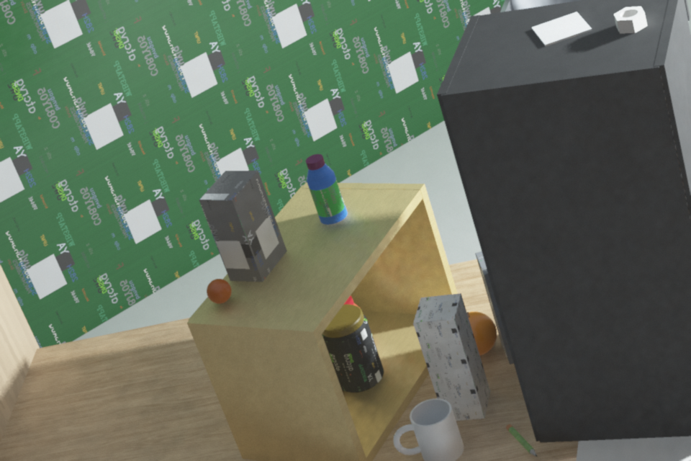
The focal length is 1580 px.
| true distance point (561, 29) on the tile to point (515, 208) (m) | 0.26 |
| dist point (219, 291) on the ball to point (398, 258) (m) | 0.4 |
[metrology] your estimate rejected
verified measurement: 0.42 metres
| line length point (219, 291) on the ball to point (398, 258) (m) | 0.42 |
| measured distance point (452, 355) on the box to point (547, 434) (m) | 0.2 |
